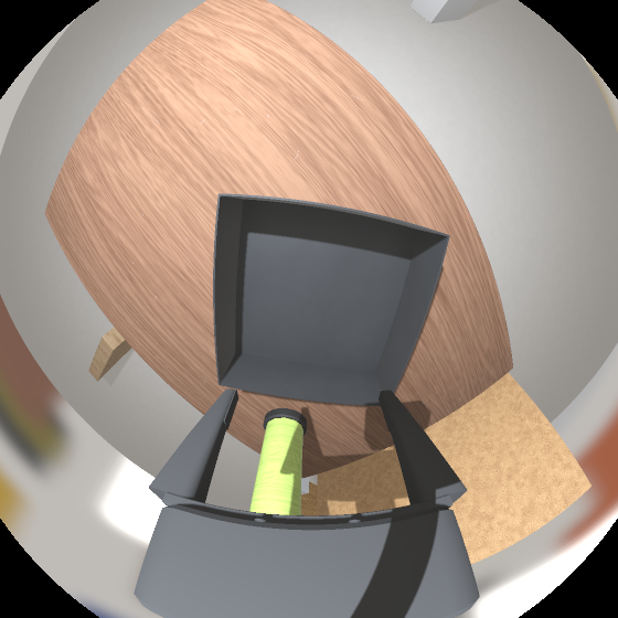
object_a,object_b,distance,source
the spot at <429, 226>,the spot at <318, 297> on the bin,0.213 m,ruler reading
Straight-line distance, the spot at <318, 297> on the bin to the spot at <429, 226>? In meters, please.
0.213
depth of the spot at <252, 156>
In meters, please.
0.282
